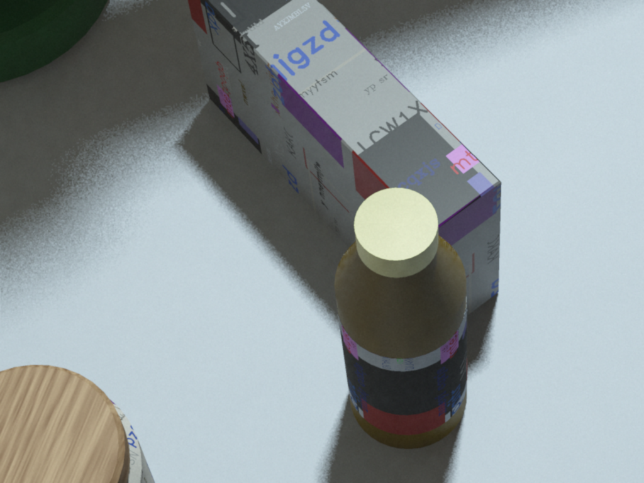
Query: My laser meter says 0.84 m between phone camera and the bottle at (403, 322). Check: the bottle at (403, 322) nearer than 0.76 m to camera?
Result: No.
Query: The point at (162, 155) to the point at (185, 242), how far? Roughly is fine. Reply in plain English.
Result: Straight line: 0.06 m.
